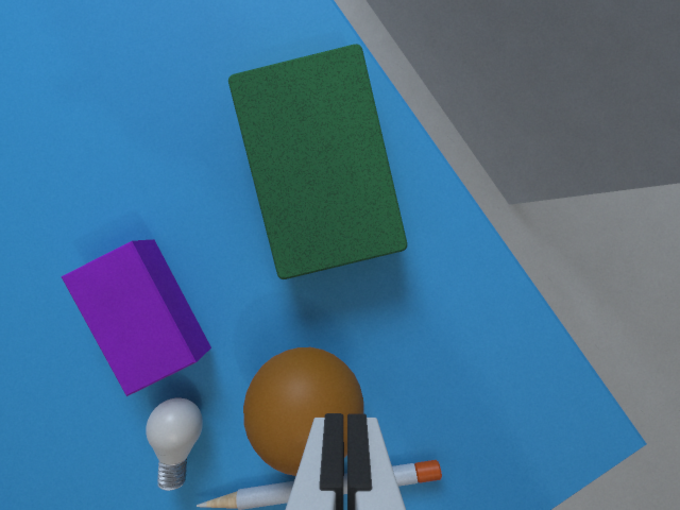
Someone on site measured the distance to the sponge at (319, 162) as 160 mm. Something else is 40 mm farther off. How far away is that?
That comes to 200 mm.

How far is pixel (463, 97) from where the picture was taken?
The camera is 736 mm from pixel (463, 97).

